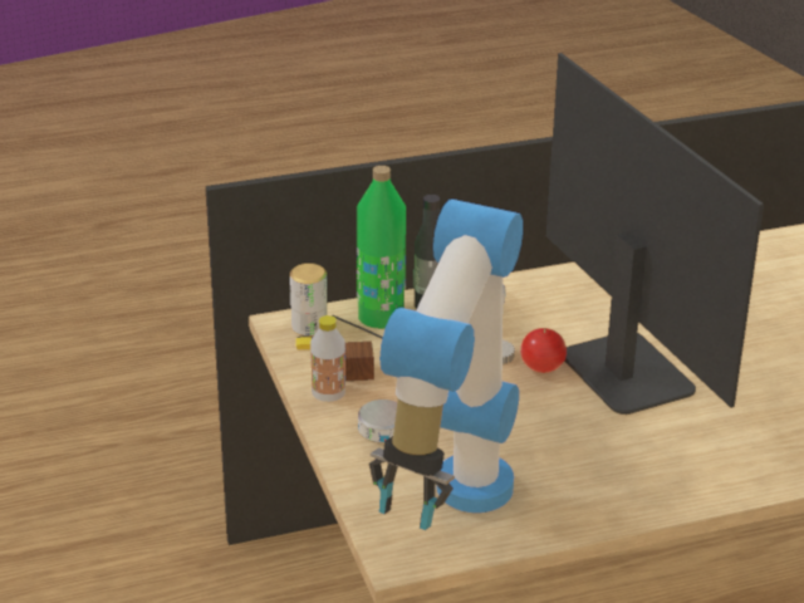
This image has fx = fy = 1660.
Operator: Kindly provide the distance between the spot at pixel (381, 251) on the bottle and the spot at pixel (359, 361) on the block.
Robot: roughly 0.21 meters
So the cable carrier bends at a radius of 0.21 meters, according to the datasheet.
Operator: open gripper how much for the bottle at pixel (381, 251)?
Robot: roughly 0.09 meters
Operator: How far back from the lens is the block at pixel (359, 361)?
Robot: roughly 2.92 meters
